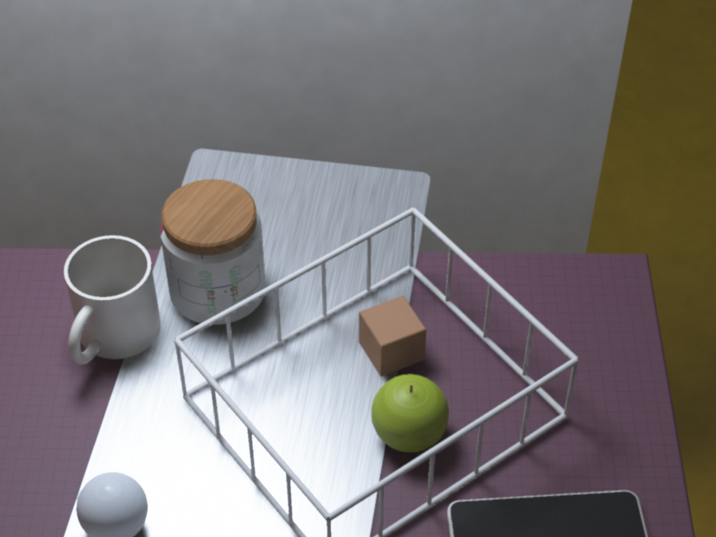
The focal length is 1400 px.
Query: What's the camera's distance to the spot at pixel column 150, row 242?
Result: 69.4 inches
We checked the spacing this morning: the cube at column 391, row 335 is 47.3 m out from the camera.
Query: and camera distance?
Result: I think there's been a mix-up: it looks like 47.3 inches, not 47.3 m.
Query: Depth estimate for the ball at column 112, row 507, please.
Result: 42.3 inches
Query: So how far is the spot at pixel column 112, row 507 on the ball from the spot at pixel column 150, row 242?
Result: 28.6 inches
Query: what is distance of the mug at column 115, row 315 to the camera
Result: 47 inches
